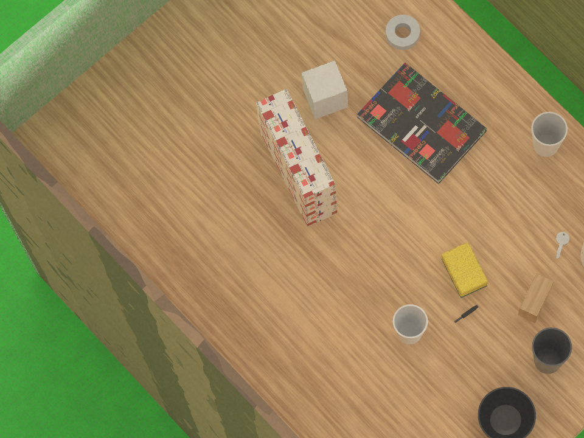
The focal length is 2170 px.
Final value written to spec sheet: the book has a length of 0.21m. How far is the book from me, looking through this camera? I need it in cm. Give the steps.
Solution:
Actual size = 21.0 cm (from the question)
Edges: (380, 88), (463, 156)
Size in pixels = sqrt((463 - 380)**2 + (156 - 88)**2) = 107 px
Distance from the camera = focal length * actual size / size in pixels = 2170 * 21.0 / 107 = 425.9 cm
